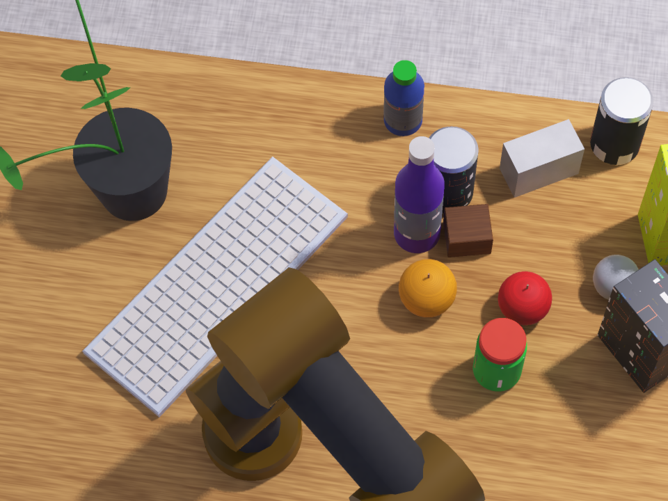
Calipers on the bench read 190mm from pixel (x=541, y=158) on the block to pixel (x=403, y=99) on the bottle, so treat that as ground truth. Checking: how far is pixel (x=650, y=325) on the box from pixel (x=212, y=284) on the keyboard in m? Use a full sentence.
Taking depth into account, pixel (x=650, y=325) on the box and pixel (x=212, y=284) on the keyboard are 0.55 m apart.
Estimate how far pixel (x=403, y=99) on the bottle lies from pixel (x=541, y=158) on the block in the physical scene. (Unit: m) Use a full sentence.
Measured point to point, pixel (x=541, y=158) on the block and pixel (x=403, y=99) on the bottle are 0.19 m apart.
